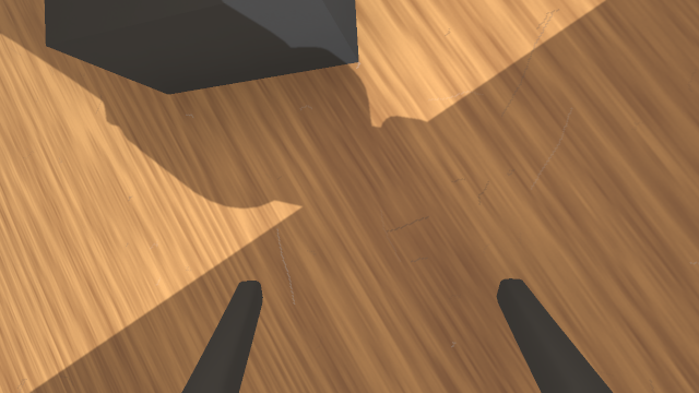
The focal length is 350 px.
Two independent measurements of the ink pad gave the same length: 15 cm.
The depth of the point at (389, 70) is 13 cm.
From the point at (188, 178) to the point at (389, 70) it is 10 cm.
